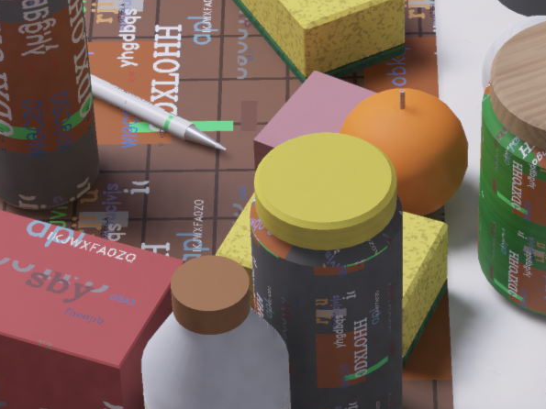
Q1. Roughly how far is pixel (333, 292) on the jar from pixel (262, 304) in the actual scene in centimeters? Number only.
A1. 3.9

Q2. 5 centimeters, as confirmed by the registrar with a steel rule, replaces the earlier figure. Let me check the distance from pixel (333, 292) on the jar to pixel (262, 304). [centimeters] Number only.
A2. 5

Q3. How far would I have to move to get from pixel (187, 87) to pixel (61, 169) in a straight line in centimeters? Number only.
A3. 13.6

